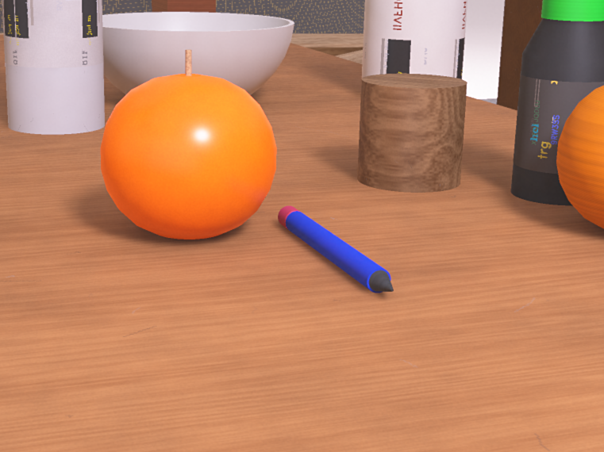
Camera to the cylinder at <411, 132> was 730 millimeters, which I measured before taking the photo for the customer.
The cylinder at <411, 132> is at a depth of 730 millimeters.
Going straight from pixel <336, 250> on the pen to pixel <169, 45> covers 444 millimeters.
